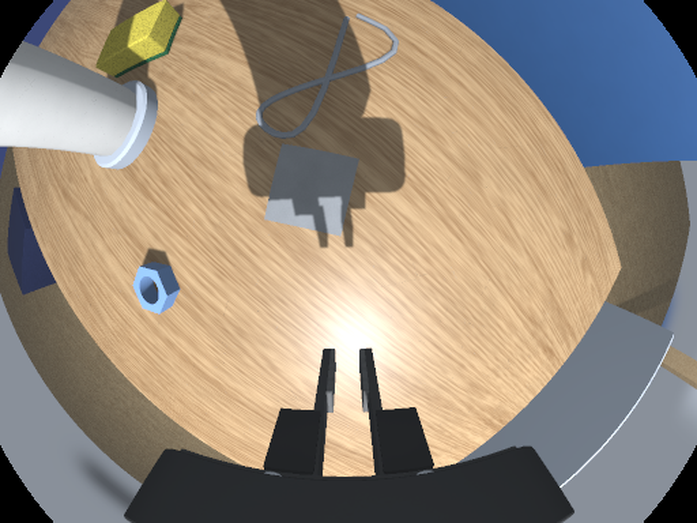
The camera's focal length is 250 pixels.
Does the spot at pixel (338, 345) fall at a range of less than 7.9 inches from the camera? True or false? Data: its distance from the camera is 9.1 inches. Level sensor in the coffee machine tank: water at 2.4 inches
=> False
